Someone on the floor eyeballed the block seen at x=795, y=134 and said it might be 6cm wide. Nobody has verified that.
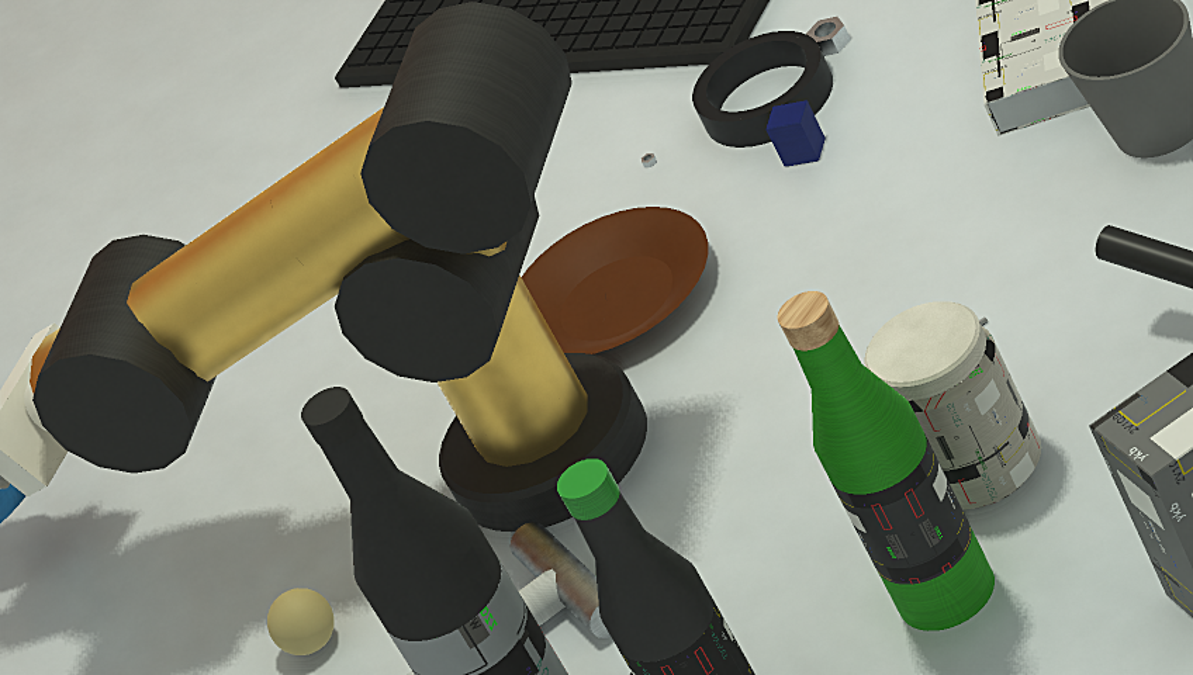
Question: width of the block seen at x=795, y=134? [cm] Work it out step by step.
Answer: Depth: about 258.4 cm
Opposite edges: (774, 144), (817, 123)
Size in pixels = sqrt((817 - 774)^2 + (144 - 123)^2) = 48 px
Focal length: about 3780 px
True size = depth * size in pixels / focal length = 258.4 * 48 / 3780 = 3.3 cm
